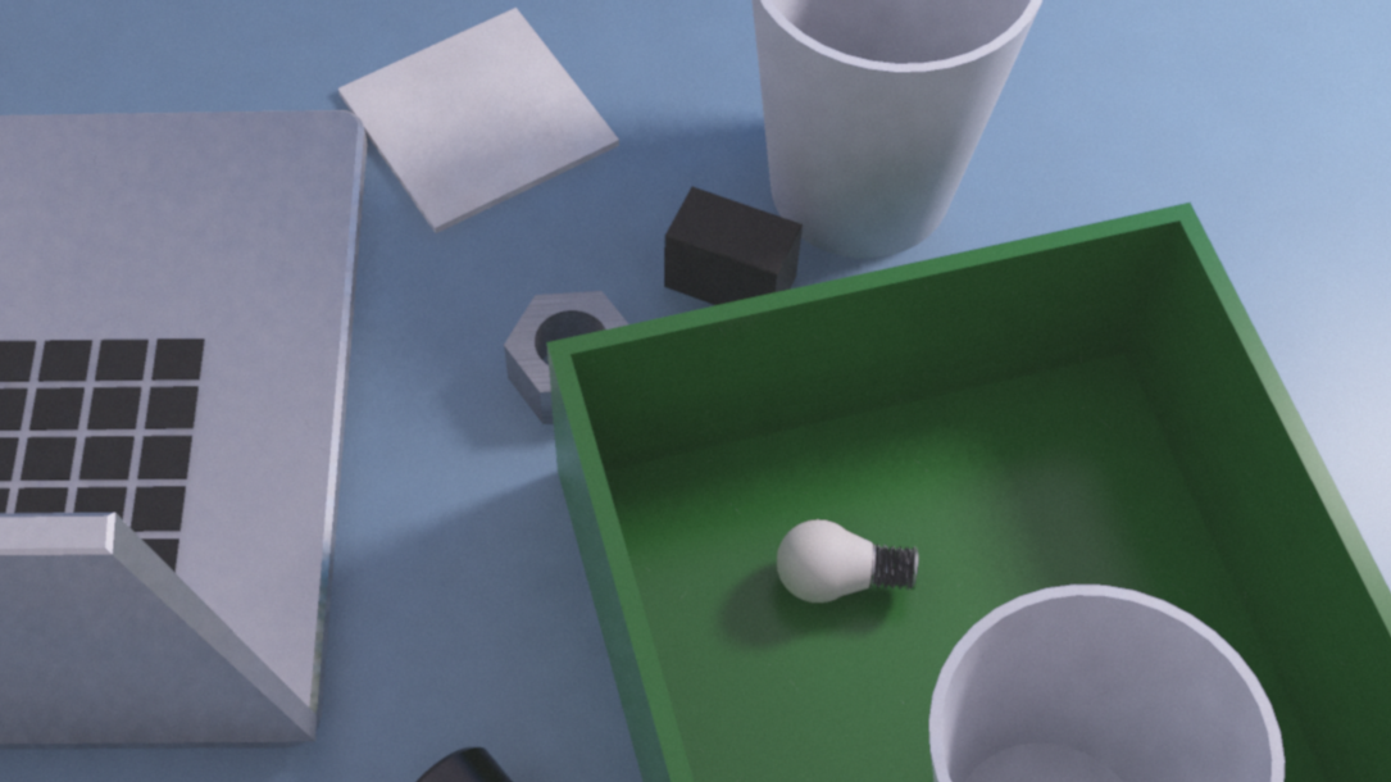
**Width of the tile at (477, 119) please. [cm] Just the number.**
7.6

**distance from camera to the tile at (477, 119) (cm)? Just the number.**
66.8

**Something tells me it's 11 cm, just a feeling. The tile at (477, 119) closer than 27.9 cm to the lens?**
No

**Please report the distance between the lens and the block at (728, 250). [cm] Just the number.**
60.3

